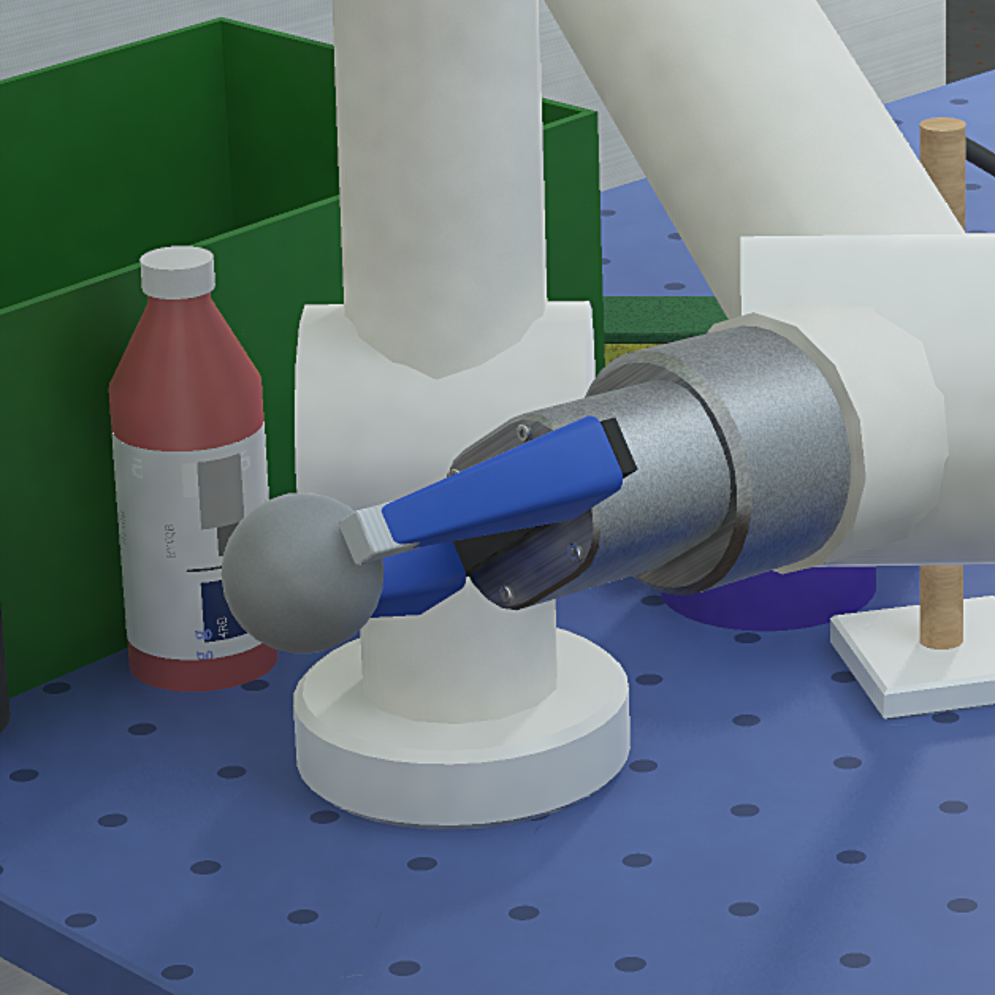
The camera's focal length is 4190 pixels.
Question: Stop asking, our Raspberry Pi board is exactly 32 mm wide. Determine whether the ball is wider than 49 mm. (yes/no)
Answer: no

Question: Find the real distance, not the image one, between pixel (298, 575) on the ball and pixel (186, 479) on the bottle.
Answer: 667 mm

